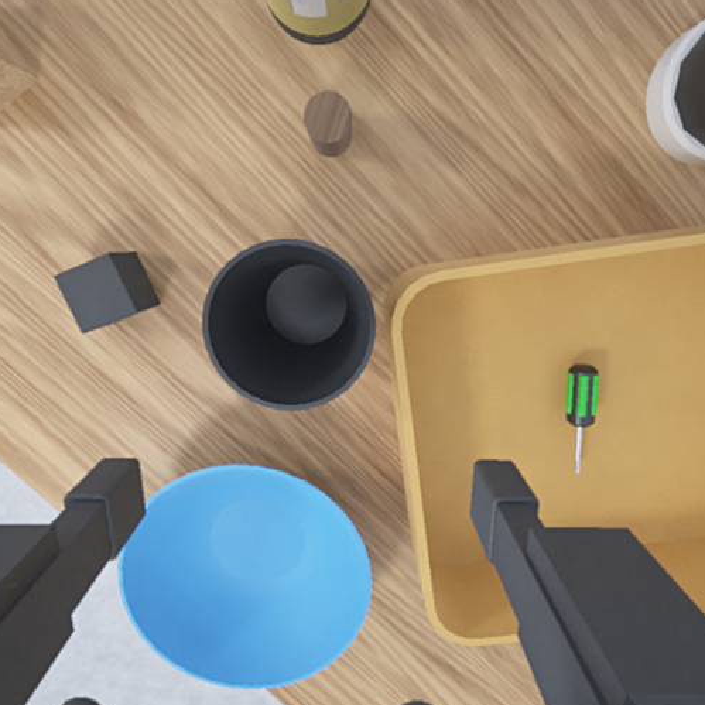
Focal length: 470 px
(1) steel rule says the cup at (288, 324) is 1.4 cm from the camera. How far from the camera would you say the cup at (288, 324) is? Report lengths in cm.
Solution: 1.4 cm can't be right. It looks like about 34.5 cm.
